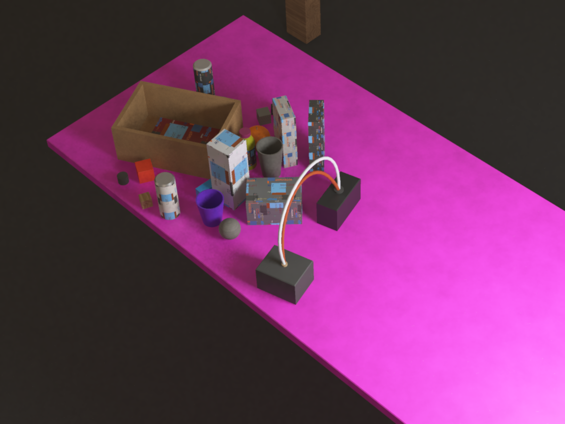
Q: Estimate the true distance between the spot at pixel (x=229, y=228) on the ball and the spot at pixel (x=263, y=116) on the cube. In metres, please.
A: approximately 0.44 m
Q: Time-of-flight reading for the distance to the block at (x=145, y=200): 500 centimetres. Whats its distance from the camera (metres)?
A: 5 m
